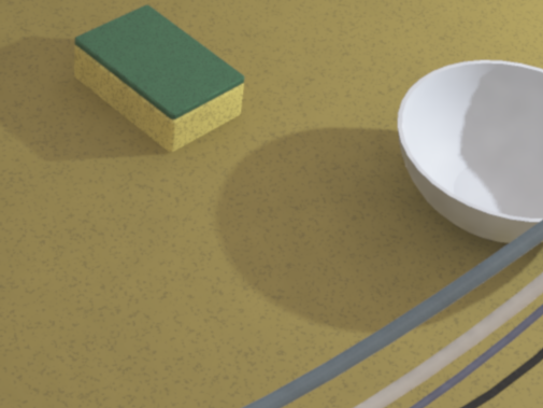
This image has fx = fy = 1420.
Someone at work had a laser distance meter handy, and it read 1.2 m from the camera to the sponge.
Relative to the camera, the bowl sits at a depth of 1.266 m.
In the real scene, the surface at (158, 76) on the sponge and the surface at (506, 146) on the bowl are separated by 0.312 m, point to point.
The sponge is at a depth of 1.2 m.
